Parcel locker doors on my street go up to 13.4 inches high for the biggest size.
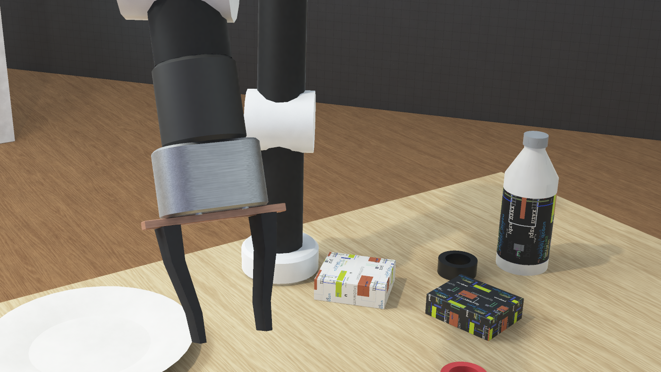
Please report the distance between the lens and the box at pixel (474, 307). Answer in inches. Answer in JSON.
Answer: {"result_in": 39.9}
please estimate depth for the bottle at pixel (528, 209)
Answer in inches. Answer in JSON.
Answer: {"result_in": 43.9}
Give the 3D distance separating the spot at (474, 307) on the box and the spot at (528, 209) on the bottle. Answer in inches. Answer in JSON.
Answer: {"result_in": 6.6}
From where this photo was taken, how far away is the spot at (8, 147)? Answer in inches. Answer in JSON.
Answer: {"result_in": 135.3}
